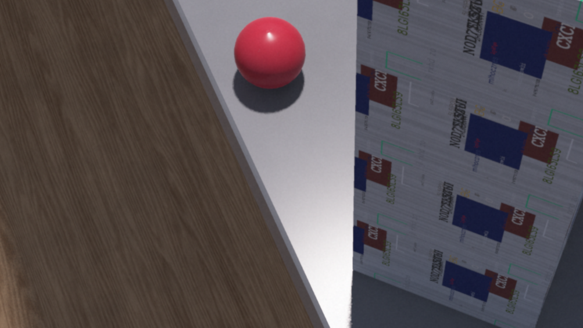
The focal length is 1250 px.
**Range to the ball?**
52.5 centimetres

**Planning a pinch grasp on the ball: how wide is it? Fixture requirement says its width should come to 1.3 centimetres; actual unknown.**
3 centimetres

